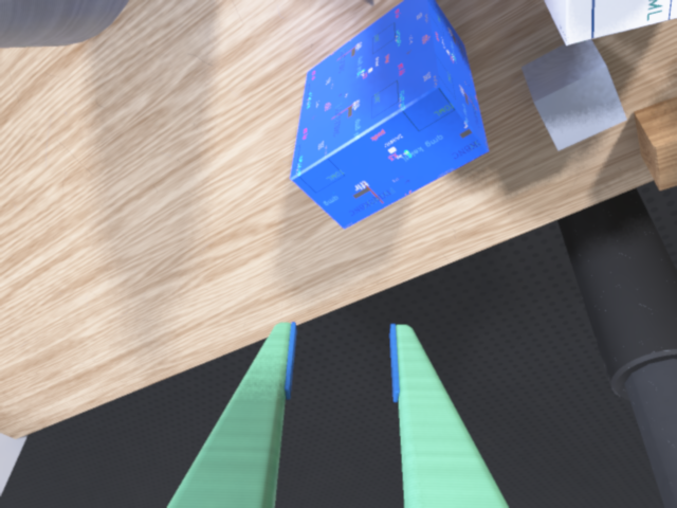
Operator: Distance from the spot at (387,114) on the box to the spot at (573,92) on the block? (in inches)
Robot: 4.4 in.
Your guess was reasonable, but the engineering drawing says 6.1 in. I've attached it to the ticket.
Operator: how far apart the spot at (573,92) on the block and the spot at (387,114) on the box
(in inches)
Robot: 6.1 in.
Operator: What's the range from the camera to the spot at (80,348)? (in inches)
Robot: 28.9 in.
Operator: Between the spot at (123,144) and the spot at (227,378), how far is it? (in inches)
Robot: 80.6 in.
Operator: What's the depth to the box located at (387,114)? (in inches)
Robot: 12.2 in.
